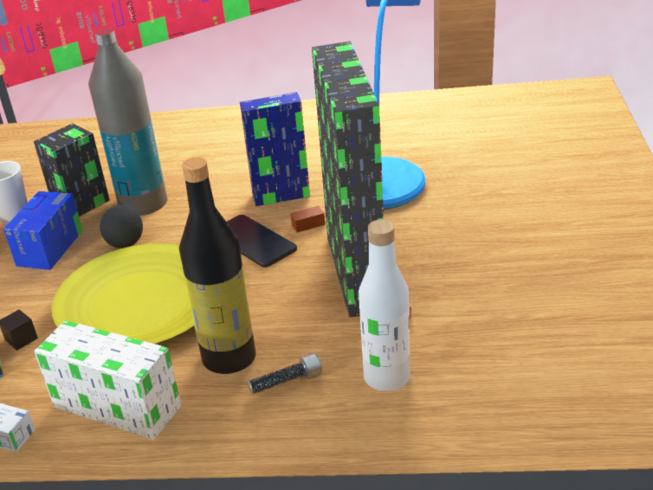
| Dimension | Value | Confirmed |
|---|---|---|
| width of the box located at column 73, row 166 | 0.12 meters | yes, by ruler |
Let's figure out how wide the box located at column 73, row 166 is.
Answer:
The answer is 0.12 meters.
